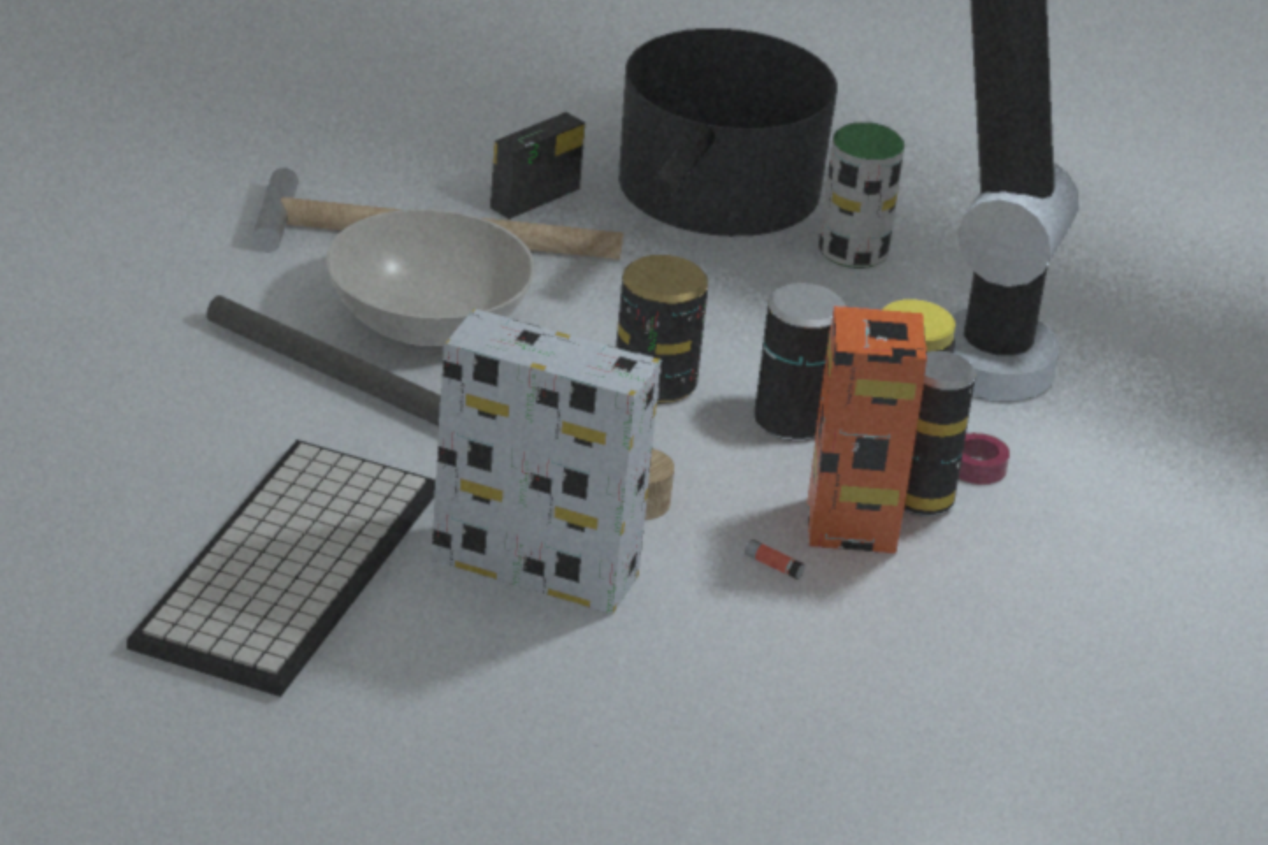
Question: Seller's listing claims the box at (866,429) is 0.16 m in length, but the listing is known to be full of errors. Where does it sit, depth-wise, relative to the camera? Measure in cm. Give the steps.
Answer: Physical span ~ 20.0 cm
Endpoints: (850, 548), (883, 309)
Apparent span = sqrt((883 - 850)**2 + (548 - 309)**2) = 241 px
Focal length ~ 3370 px
Depth = focal length * physical span / apparent span = 3370 * 20.0 / 241 = 279.7 cm
